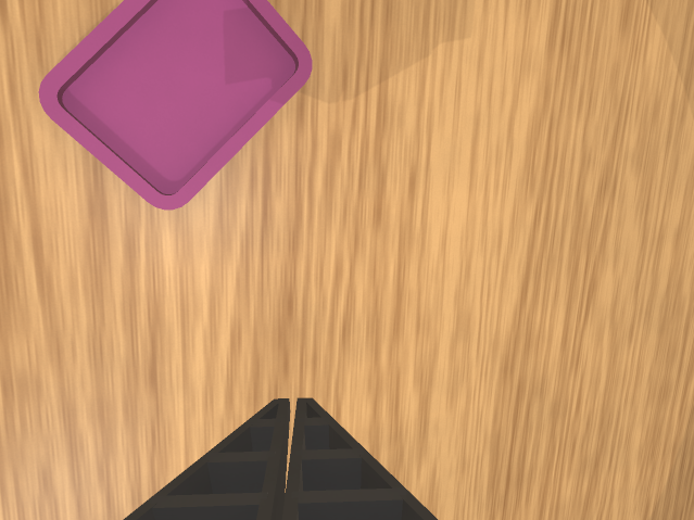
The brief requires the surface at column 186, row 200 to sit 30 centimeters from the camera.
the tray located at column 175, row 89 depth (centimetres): 19.7
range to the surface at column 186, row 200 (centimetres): 20
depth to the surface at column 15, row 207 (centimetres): 19.1
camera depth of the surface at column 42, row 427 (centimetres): 21
